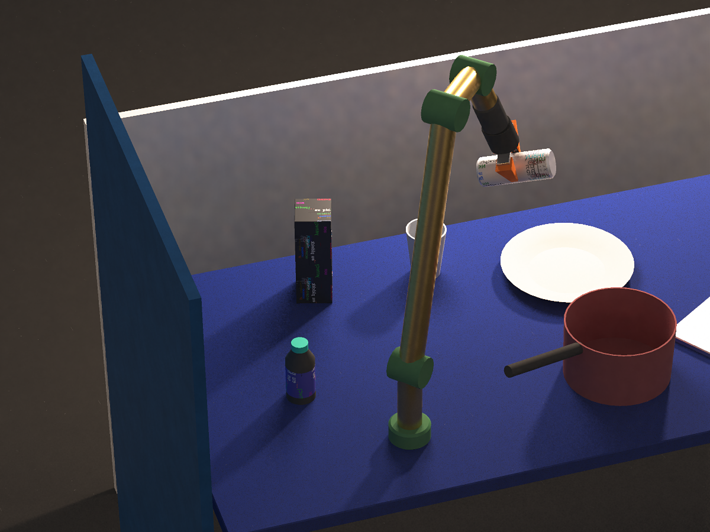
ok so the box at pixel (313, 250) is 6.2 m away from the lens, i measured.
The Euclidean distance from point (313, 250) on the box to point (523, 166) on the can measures 0.59 m.
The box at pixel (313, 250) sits 6.2 m from the camera.
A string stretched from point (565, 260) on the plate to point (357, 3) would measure 2.99 m.
